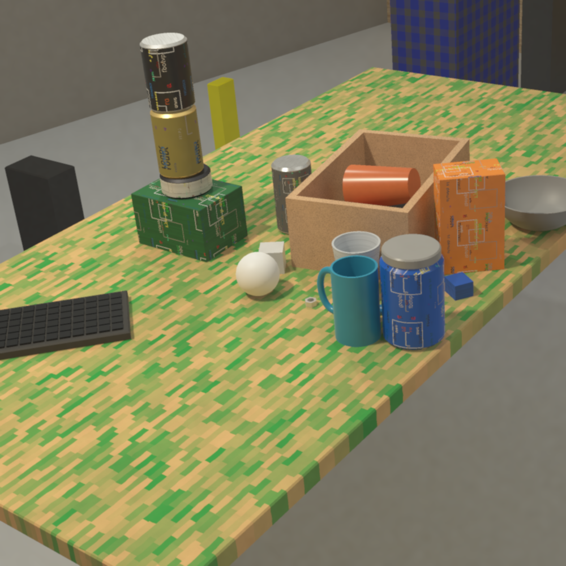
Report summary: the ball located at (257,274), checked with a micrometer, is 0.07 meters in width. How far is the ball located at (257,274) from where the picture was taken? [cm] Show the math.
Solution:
Actual size = 7.0 cm (given)
Edge pixels: (238, 283), (277, 264)
Apparent size = √((277 − 238)² + (283 − 264)²) = 43 px
Focal length ≈ 1070 px
Depth = focal length × actual size ÷ apparent size = 1070 × 7.0 ÷ 43 = 174.2 cm
